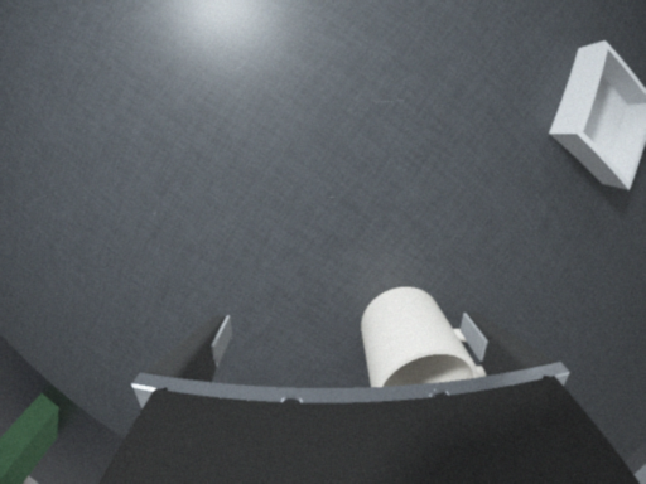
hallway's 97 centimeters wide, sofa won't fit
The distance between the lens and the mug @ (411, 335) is 18.3 centimeters.
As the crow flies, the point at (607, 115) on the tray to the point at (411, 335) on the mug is 27 centimeters.
